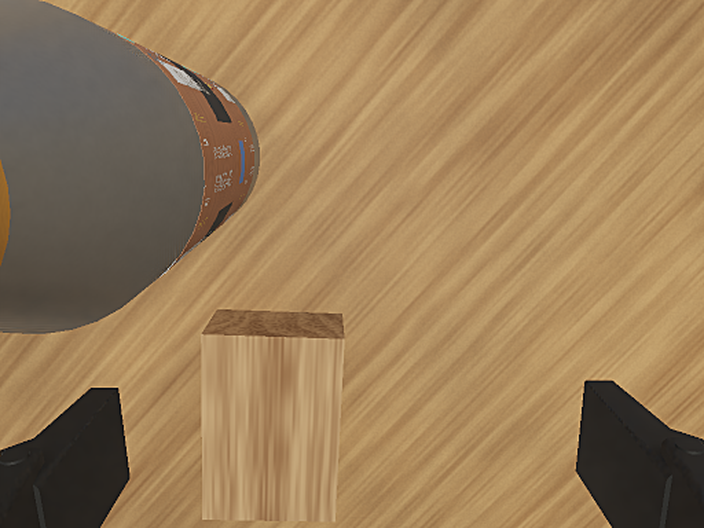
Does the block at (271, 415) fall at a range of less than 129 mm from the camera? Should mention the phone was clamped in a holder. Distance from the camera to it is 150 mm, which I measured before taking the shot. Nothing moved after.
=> No
